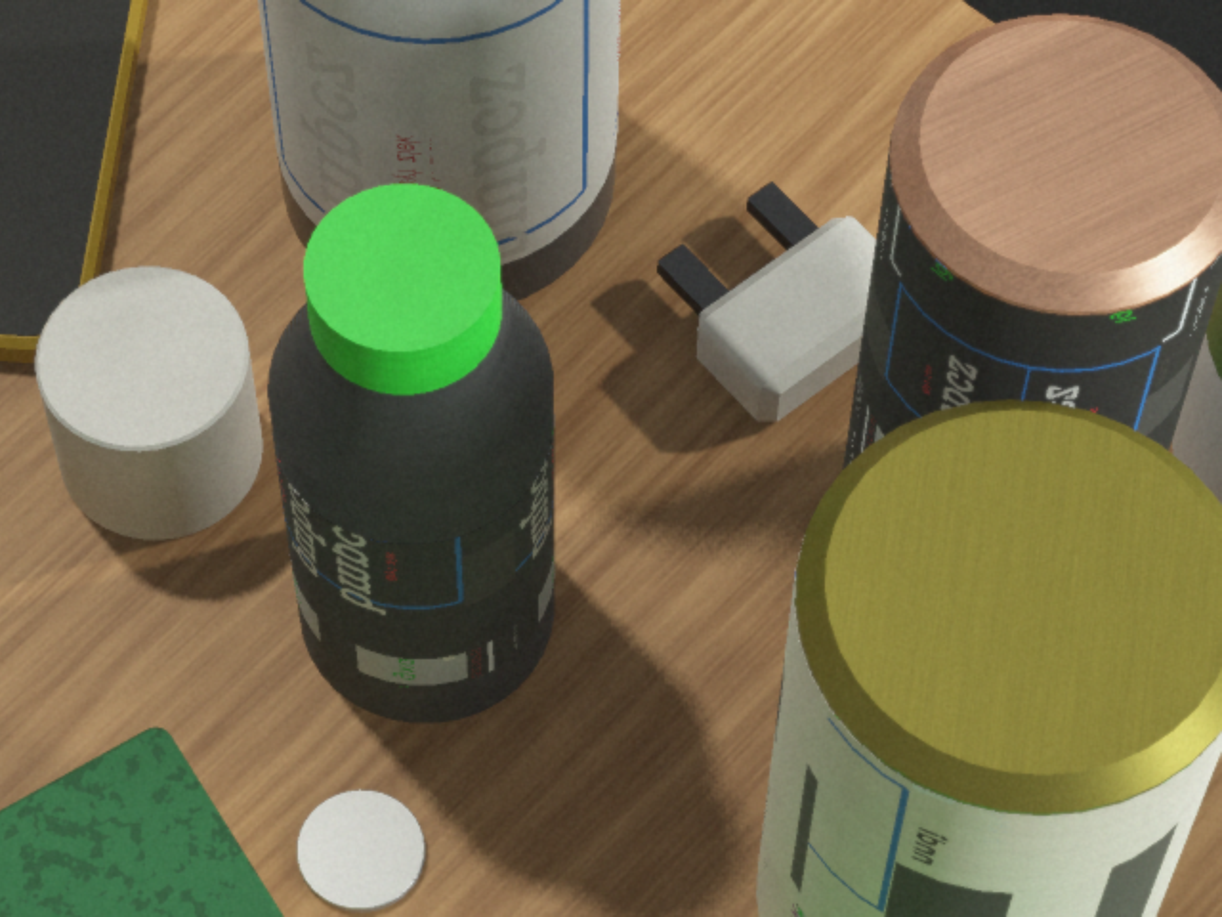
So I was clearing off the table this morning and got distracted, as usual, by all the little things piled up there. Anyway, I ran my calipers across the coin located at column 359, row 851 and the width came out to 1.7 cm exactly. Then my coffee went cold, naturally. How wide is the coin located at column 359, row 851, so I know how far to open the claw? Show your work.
Physical span ≈ 1.7 cm (from the question)
Answer: 1.7 cm
